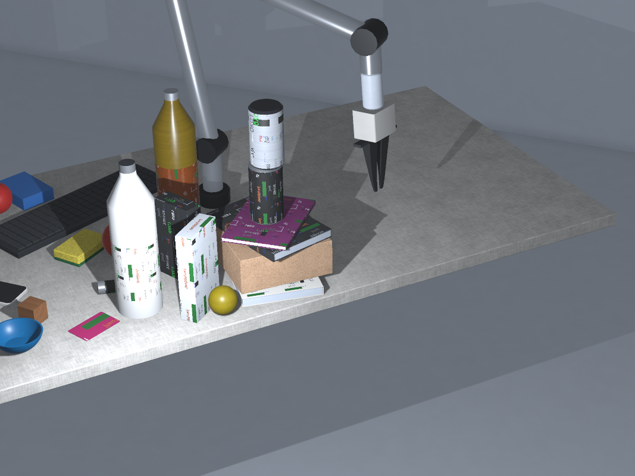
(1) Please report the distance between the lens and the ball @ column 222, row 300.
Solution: 2.45 m
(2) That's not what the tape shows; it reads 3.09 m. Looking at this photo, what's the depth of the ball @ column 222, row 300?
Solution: 3.09 m
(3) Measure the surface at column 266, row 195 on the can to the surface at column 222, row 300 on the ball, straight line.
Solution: 0.28 m
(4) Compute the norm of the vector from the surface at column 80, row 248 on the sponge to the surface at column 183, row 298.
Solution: 0.42 m
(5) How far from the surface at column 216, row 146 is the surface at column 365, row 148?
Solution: 0.44 m
